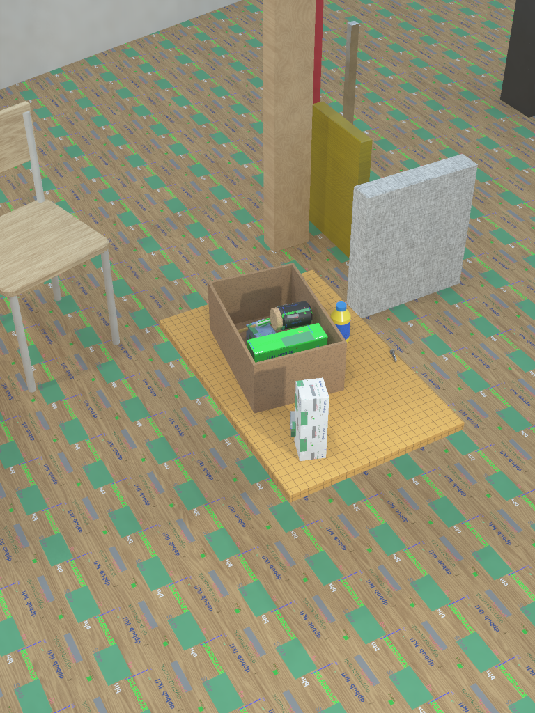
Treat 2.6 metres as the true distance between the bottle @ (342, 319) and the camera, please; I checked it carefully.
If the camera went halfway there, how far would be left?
That would be 1.3 metres.

